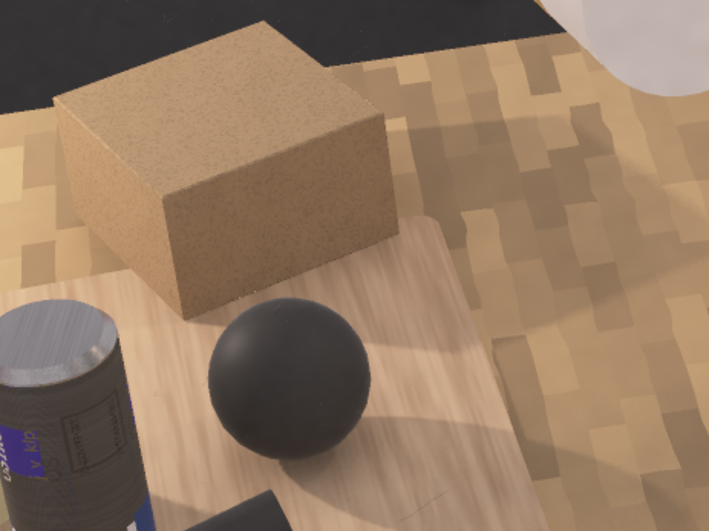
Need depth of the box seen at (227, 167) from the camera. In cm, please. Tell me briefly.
Maybe 127.5 centimeters.

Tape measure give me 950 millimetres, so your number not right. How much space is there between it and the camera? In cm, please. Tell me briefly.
95 centimeters, as you mentioned.

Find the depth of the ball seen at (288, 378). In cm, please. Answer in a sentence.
That's 86.1 centimeters.

